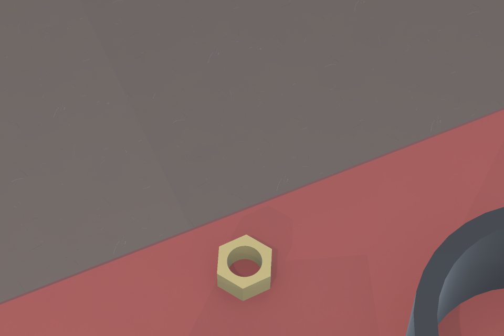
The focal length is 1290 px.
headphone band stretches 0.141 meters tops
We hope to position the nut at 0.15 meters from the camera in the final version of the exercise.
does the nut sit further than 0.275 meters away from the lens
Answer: Yes.
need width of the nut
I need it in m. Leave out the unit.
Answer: 0.019
